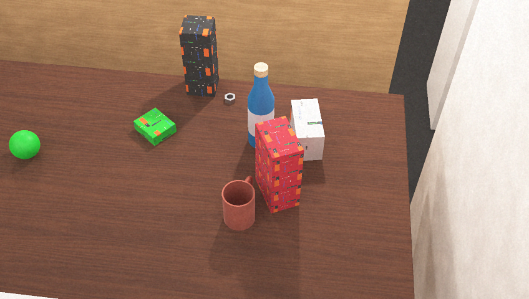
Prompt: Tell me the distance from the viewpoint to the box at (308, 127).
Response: 1.32 meters

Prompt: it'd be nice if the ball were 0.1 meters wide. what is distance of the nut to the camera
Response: 1.5 meters

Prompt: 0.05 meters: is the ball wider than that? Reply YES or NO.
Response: YES

